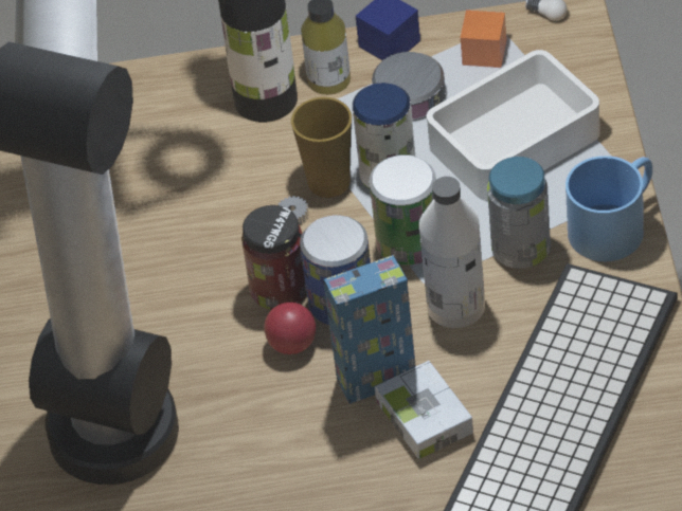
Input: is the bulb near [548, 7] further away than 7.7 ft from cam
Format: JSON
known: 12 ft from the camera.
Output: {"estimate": true}
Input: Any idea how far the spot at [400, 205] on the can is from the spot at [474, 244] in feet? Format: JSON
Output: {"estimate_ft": 0.4}
